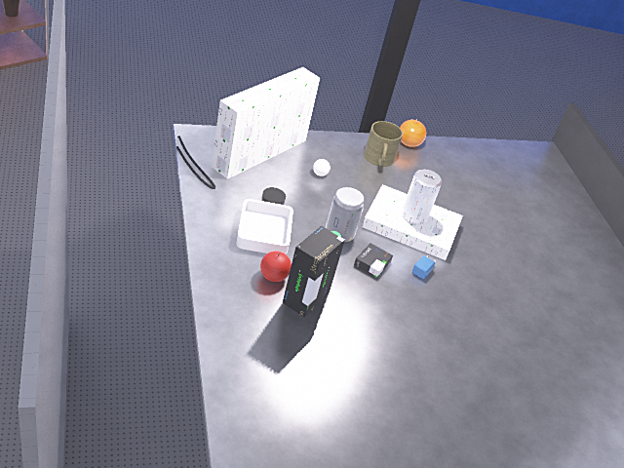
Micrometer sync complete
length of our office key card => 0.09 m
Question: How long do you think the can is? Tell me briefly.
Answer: Roughly 0.13 m at its longest.

